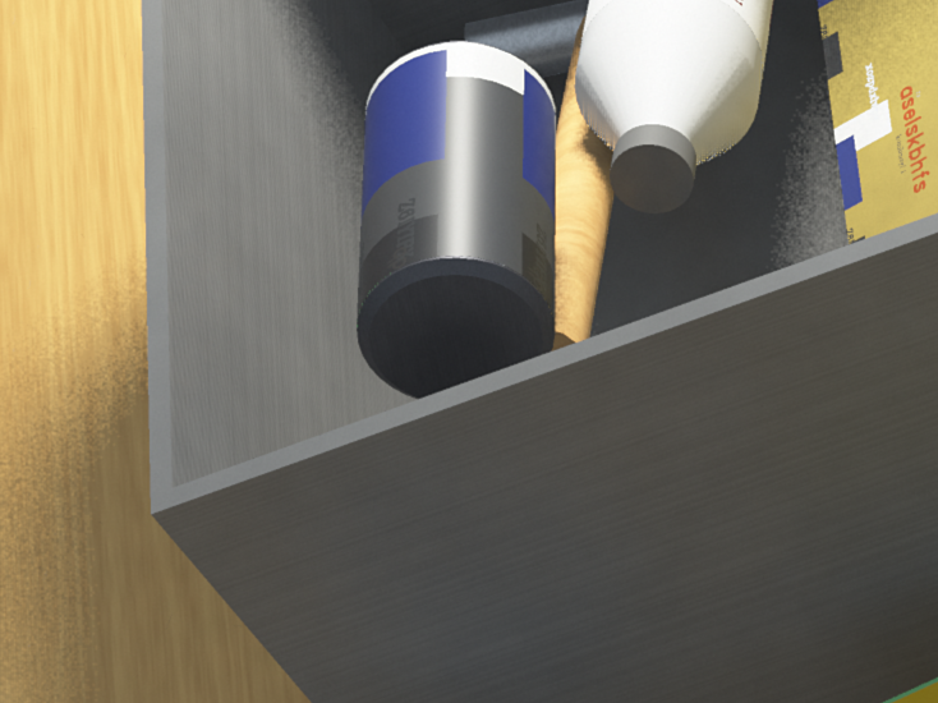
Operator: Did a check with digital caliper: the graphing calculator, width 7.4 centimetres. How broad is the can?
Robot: 7 centimetres
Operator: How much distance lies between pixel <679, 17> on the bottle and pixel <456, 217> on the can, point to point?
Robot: 19 centimetres
